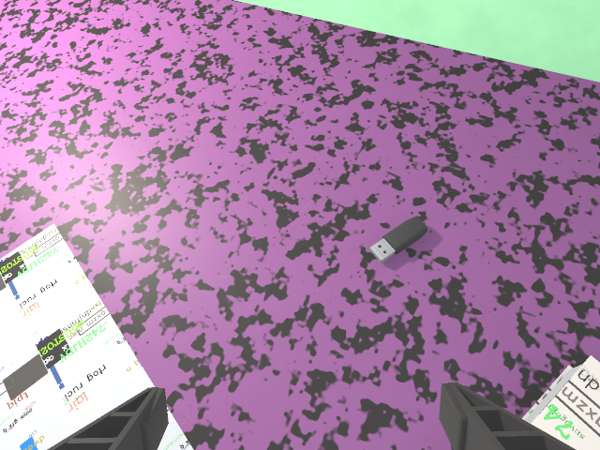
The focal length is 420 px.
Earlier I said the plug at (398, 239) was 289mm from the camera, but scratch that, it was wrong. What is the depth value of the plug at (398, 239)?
The plug at (398, 239) has a depth from the camera of 278mm.
